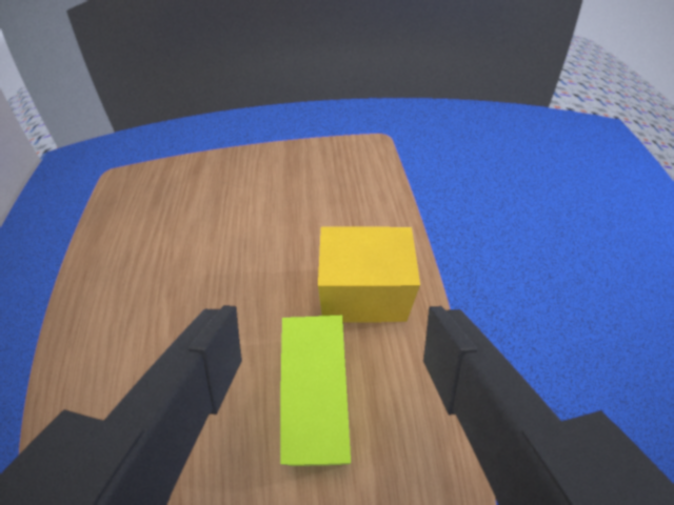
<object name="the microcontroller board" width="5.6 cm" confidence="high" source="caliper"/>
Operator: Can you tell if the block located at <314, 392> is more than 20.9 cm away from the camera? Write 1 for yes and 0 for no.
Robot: 0
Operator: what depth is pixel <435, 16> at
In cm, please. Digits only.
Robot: 51.1
